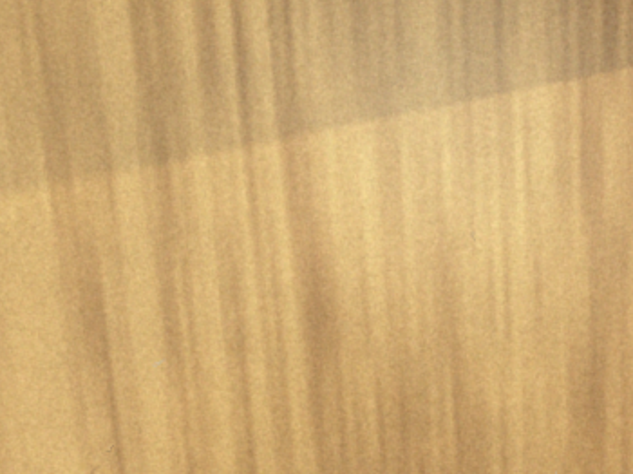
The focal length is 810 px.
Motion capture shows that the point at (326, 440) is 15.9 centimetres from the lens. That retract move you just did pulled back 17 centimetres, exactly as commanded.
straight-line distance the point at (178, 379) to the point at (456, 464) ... 5.6 centimetres
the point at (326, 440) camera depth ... 15.9 centimetres
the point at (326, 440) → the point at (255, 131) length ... 6.1 centimetres
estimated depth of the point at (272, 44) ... 14.4 centimetres
